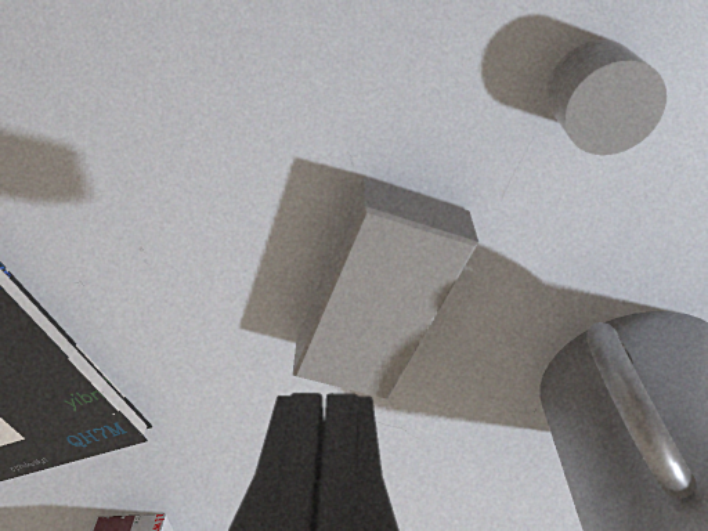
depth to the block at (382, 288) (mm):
203
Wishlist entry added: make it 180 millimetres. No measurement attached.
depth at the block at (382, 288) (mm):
203
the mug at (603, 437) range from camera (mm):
211
